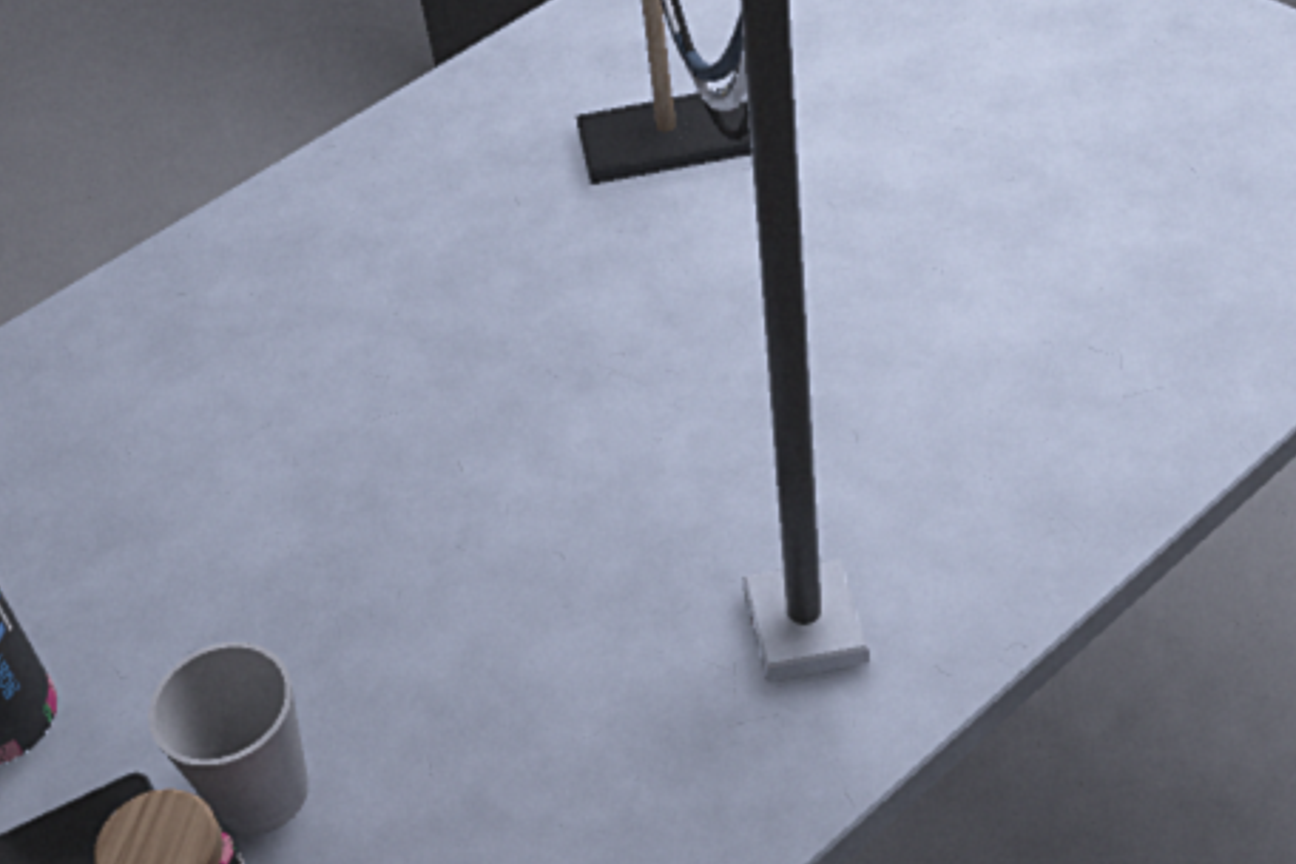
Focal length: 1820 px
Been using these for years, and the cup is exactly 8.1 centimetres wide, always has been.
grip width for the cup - 8.1 centimetres
